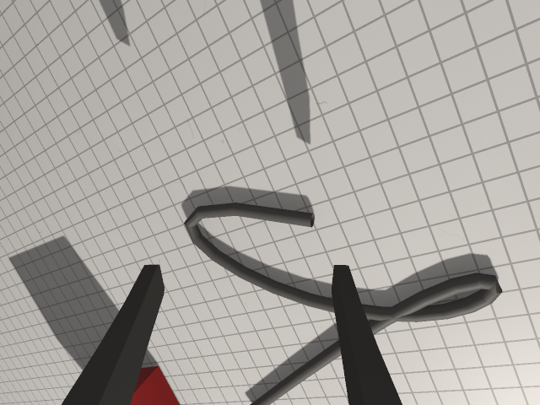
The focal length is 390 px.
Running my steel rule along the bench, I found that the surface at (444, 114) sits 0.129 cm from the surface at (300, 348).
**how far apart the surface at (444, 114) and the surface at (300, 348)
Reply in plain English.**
It looks closer to 0.129 metres, so I'd double-check that 0.129 cm.

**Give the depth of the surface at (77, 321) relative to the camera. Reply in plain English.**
That's 0.263 metres.

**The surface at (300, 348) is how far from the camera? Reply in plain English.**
0.196 metres.

